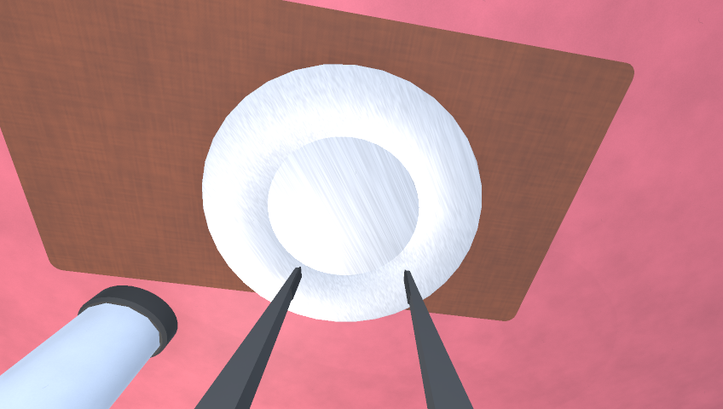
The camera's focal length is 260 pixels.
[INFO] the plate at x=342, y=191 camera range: 0.23 m
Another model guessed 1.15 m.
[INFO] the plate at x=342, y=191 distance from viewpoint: 0.23 m
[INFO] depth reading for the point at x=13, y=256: 0.26 m
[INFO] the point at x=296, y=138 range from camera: 0.21 m
